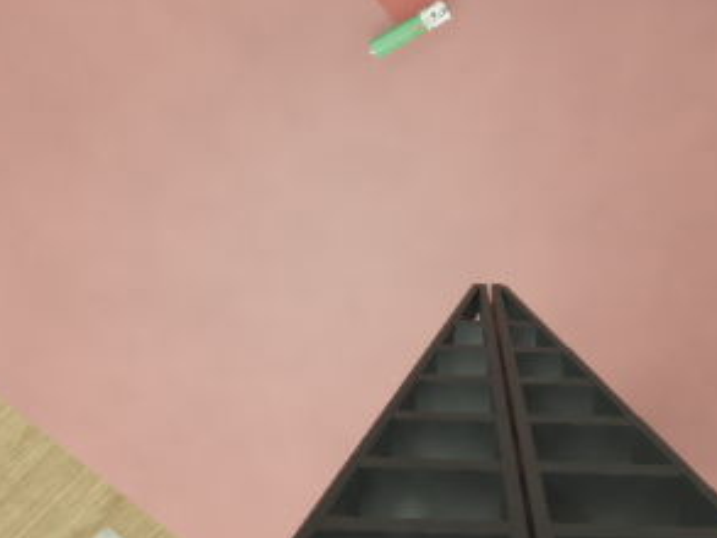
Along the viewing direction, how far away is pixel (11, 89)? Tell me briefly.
Somewhere near 36.4 centimeters.
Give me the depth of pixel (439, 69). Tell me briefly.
Pixel (439, 69) sits about 32.5 centimeters away.
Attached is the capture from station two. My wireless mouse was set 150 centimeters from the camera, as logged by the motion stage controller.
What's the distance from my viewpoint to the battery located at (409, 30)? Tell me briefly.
It's 30.8 centimeters away.
